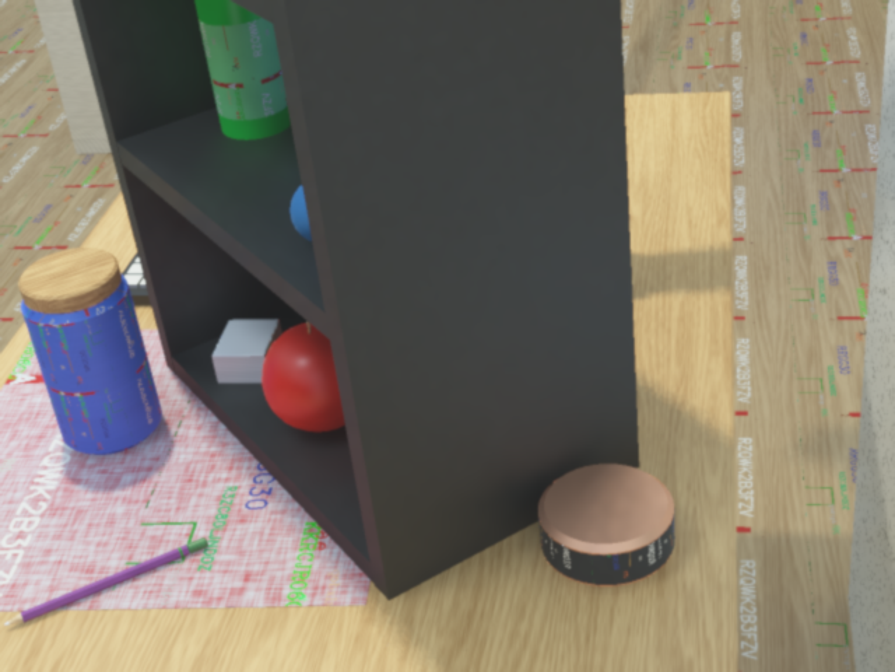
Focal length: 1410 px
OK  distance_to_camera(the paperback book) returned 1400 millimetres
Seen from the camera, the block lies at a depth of 1057 millimetres.
